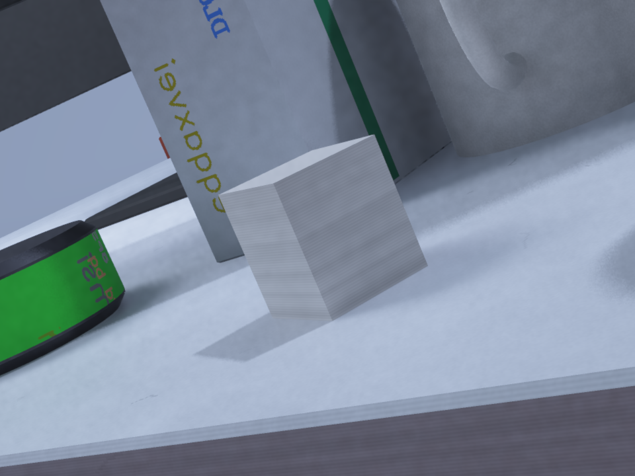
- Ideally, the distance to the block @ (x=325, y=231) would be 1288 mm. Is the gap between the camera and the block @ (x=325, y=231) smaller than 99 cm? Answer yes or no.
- yes
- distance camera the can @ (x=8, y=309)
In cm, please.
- 34.9 cm
